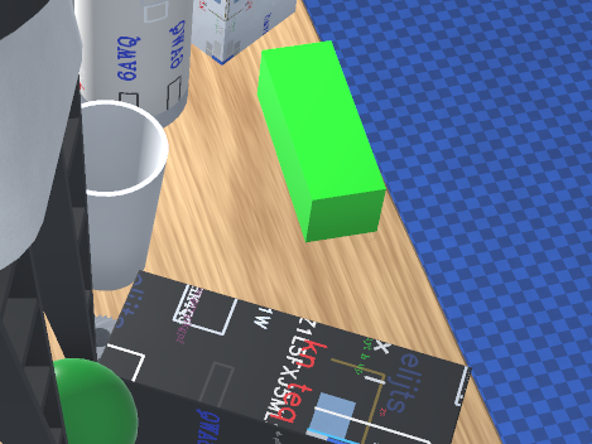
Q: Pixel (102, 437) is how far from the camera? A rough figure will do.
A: 19 in
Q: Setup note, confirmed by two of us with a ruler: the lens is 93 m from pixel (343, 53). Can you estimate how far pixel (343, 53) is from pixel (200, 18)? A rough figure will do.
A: 53 in
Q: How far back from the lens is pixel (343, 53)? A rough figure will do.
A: About 93 in, going by the photo. Is 93 m a typo?
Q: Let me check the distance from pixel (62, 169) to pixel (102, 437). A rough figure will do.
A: 3 in
